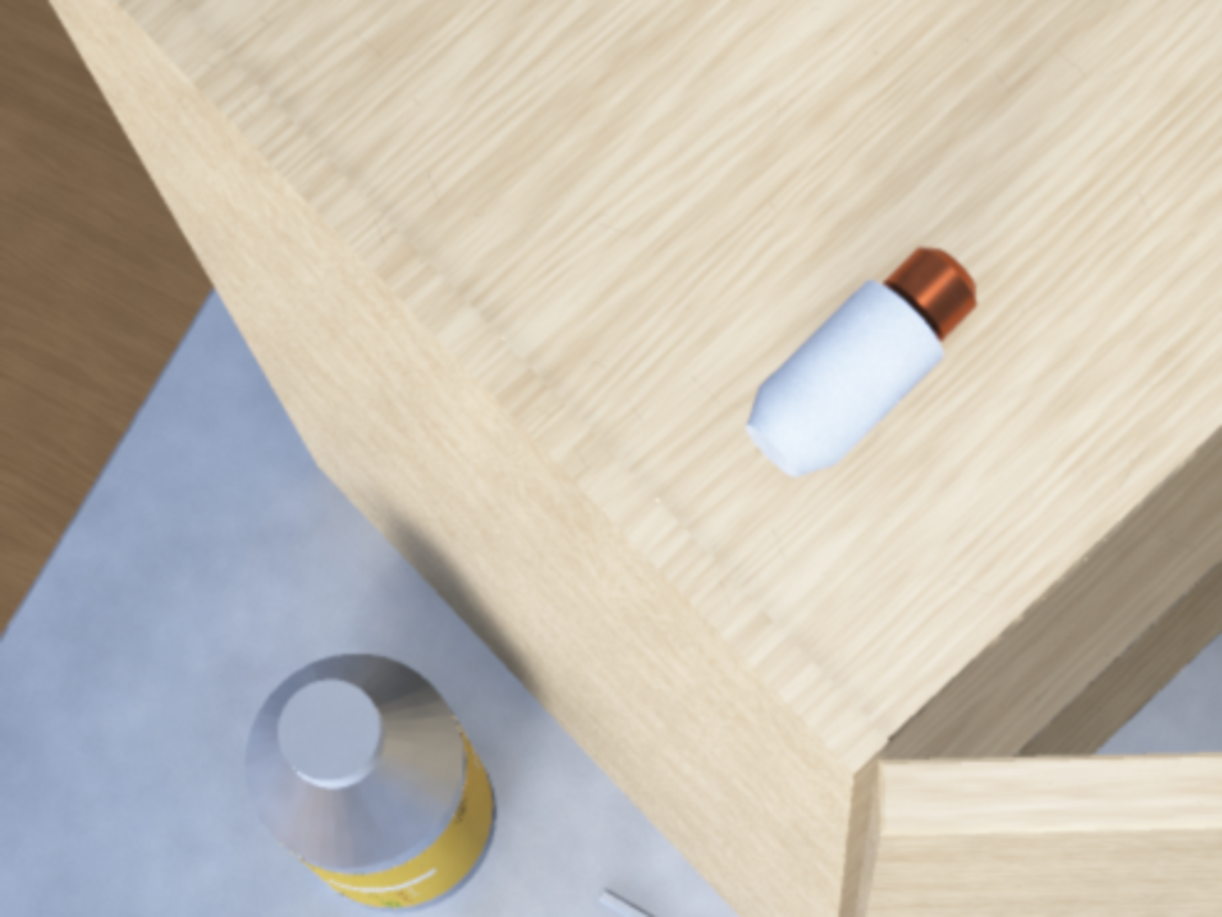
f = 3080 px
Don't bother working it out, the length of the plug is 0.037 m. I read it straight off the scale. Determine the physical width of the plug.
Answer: Measured across, the plug comes to 0.014 m.
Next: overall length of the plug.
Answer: The overall length of the plug works out to 0.037 m.
